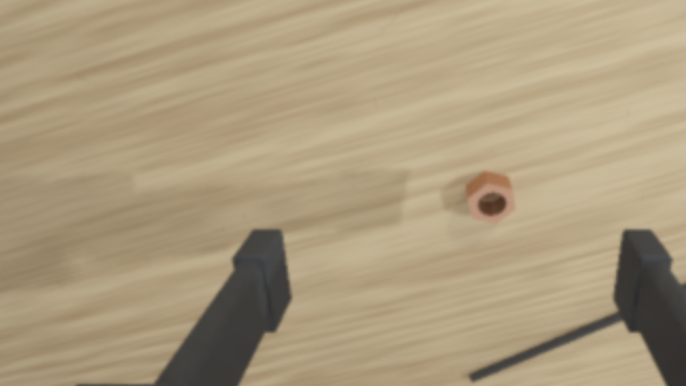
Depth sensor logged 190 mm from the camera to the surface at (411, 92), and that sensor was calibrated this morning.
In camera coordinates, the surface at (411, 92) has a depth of 190 mm.
